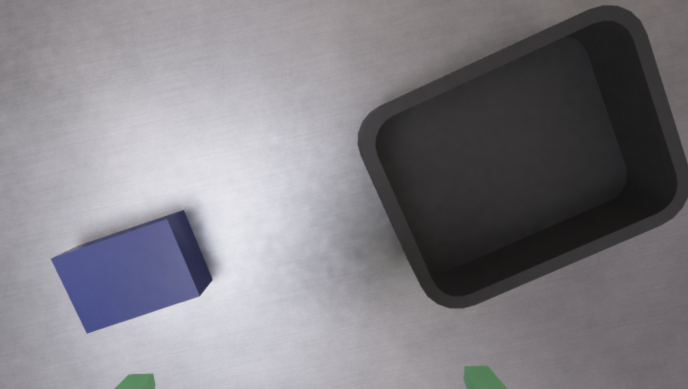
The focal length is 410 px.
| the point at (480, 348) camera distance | 181 mm |
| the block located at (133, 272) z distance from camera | 156 mm |
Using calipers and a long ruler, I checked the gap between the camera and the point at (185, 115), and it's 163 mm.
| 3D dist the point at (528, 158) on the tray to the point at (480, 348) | 86 mm |
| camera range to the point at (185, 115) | 163 mm |
